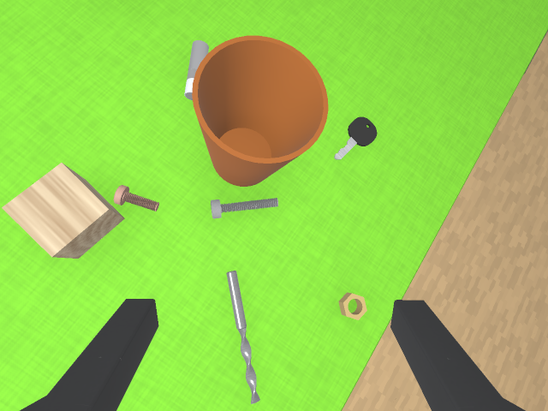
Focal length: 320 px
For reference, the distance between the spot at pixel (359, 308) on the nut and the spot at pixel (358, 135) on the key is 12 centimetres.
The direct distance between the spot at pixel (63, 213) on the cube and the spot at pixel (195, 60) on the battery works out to 12 centimetres.
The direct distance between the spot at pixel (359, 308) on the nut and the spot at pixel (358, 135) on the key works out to 12 centimetres.
